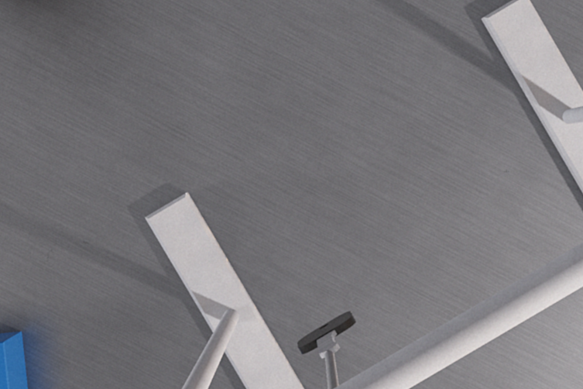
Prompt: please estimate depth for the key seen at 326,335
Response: 0.393 m

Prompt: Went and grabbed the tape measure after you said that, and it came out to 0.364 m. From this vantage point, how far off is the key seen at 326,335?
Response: 0.364 m

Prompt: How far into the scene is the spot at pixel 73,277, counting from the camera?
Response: 0.653 m

